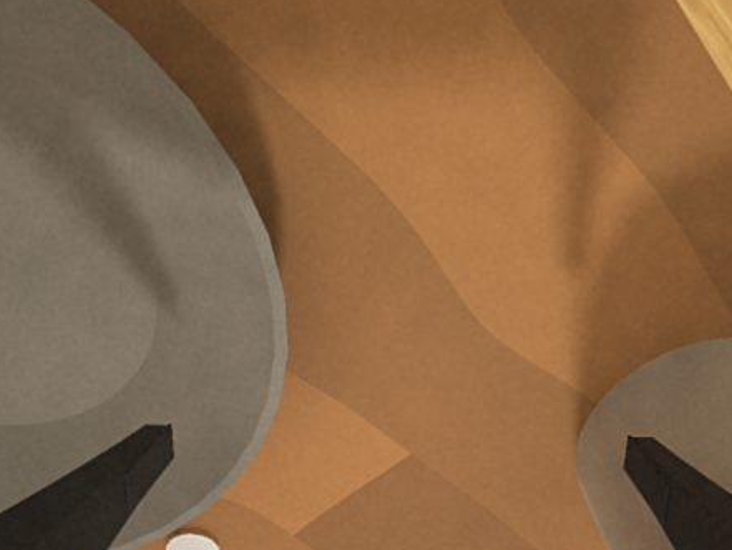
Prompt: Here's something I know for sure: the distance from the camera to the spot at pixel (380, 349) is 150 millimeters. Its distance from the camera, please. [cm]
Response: 15

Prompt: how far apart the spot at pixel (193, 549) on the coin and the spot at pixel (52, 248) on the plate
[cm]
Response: 11.9

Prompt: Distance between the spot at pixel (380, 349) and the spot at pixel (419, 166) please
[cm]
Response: 5.7

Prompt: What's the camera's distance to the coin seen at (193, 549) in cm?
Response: 18.7

